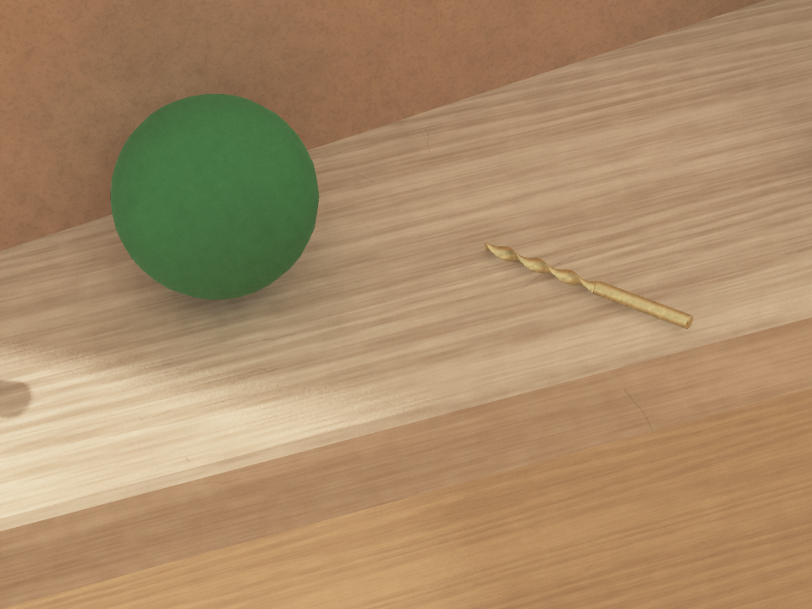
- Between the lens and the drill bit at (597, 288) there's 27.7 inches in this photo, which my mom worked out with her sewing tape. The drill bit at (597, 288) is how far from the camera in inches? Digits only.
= 27.7
